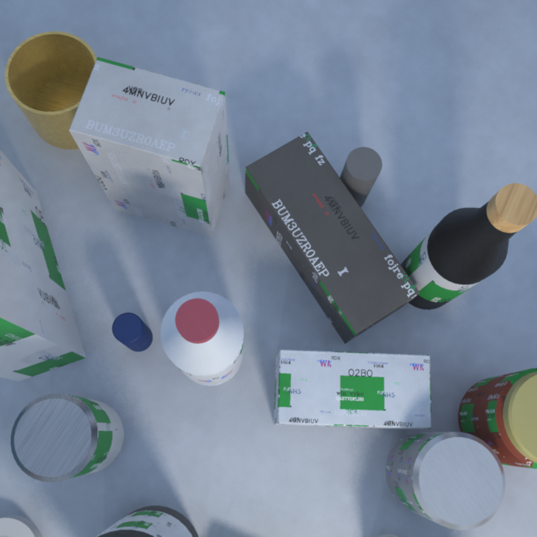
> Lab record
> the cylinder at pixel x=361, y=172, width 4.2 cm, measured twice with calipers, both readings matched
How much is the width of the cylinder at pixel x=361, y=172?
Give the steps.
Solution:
True span ≈ 4.2 cm (from the question)
There's nothing to calculate: the width is 4.2 cm.
